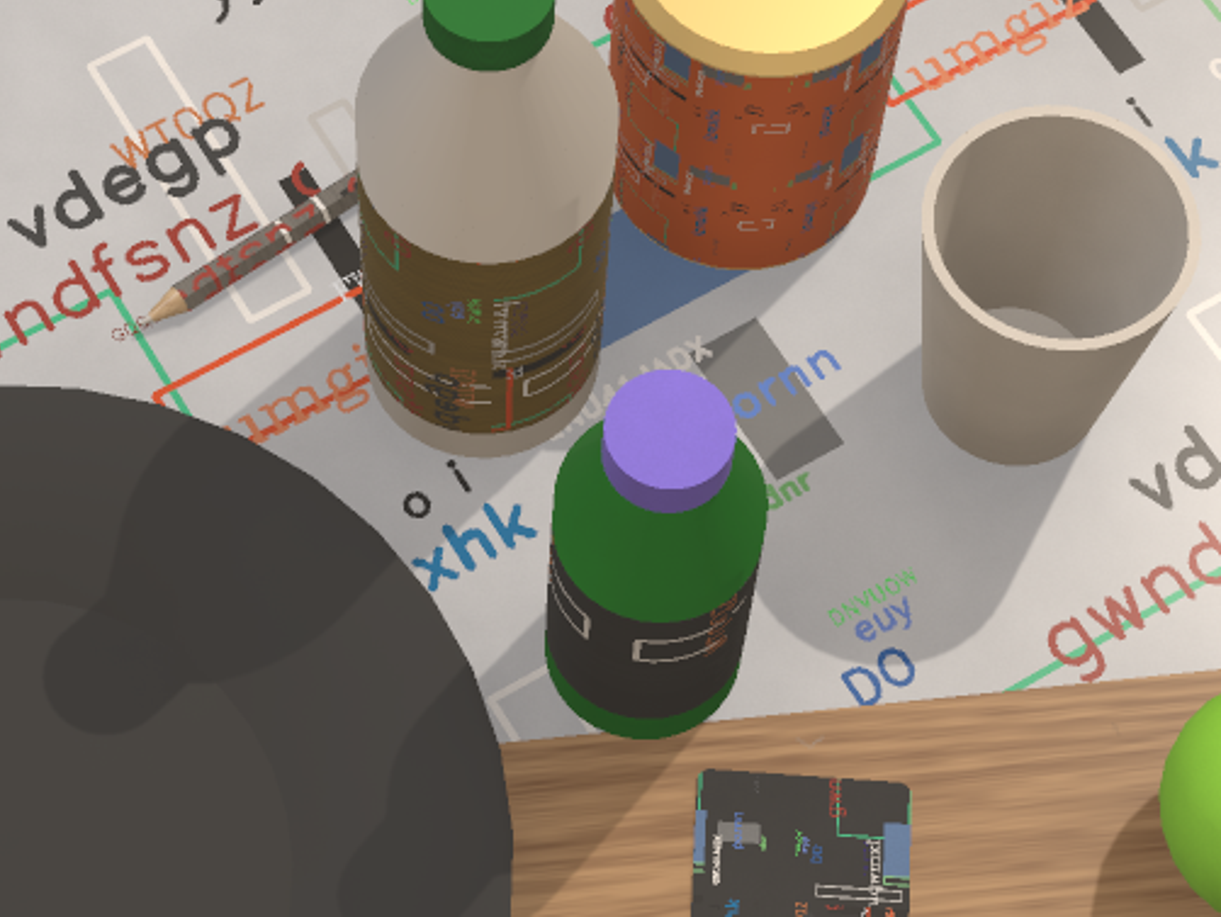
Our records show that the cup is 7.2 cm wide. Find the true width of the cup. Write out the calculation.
Physical size = 7.2 cm (your figure)
So the width is 7.2 cm.
